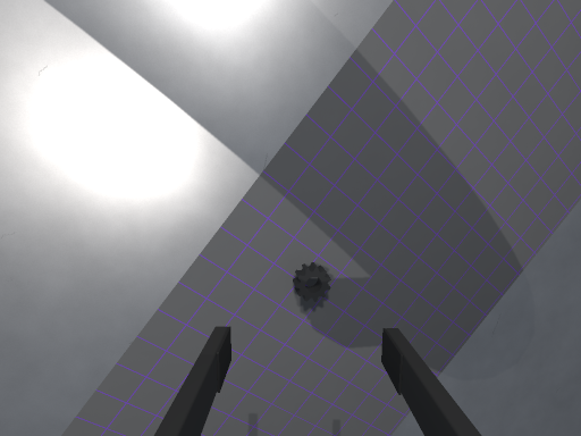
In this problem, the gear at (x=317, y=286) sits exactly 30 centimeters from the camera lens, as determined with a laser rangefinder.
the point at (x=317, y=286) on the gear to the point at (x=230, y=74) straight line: 24.7 centimeters
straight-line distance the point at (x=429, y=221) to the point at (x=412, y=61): 18.9 centimeters
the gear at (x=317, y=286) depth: 30 centimeters
